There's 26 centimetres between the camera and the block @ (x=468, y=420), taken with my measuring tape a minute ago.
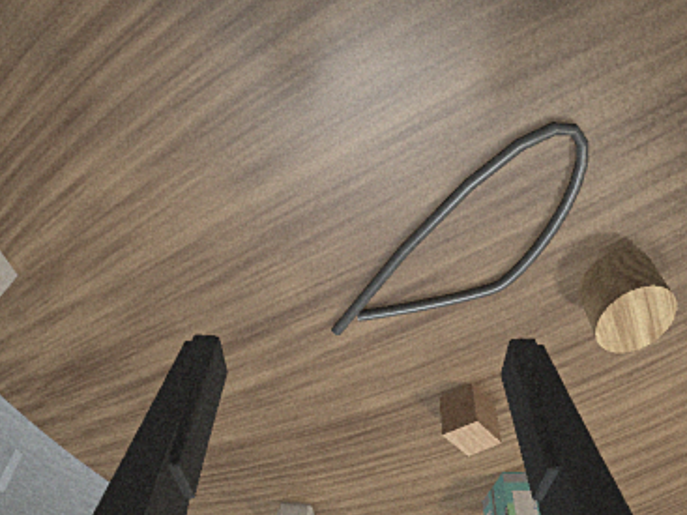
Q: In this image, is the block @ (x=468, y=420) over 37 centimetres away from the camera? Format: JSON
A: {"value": false}
